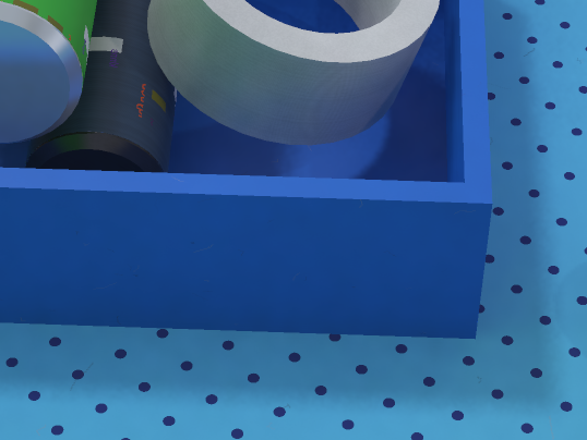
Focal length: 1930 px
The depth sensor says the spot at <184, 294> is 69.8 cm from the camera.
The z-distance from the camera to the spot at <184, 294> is 69.8 cm.
